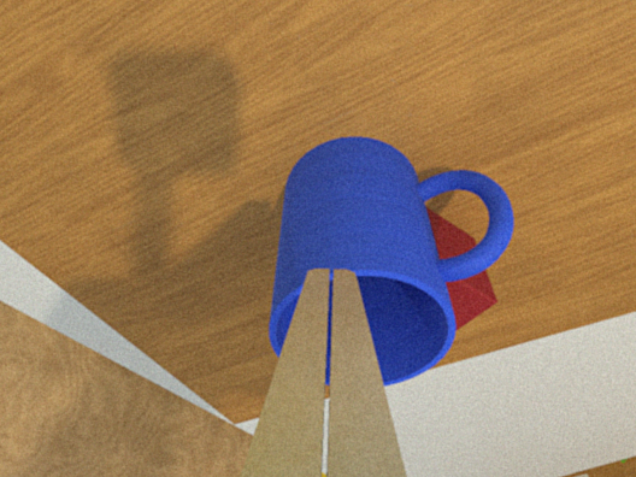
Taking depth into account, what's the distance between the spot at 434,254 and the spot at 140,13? It's about 17.1 cm.
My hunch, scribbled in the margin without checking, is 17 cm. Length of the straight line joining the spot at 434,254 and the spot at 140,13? ~17.1 cm
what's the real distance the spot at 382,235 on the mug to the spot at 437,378 I get 24.9 cm.
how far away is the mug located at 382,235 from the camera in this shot It's roughly 19.3 cm from the lens.
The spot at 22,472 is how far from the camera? 50.7 cm from the camera.
